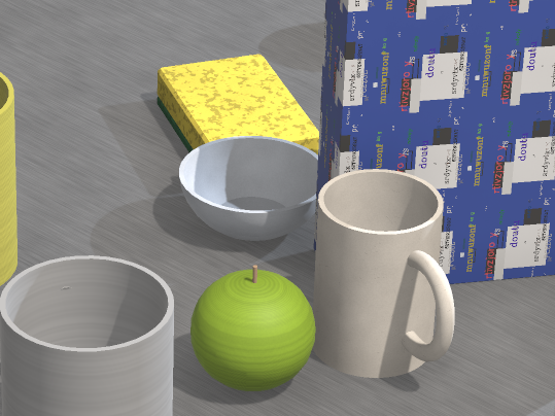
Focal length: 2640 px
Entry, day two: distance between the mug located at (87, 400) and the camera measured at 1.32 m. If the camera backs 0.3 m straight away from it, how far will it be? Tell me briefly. Going by the figure you gave, it's 1.62 m.
